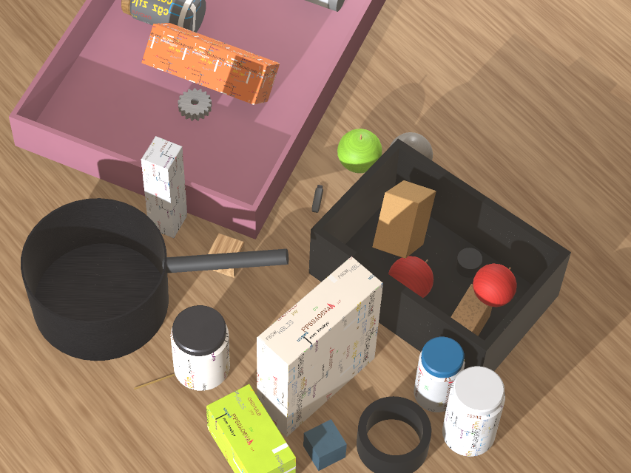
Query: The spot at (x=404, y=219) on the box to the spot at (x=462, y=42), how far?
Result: 0.43 meters.
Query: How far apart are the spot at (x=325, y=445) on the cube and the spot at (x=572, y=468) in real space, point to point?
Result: 0.34 meters.
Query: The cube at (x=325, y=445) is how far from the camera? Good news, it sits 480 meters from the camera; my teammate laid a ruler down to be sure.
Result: About 2.28 meters, going by the photo. Is 480 meters a typo?
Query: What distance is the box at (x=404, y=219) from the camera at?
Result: 2.39 meters.
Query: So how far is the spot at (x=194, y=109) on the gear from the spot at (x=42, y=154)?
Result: 0.24 meters.
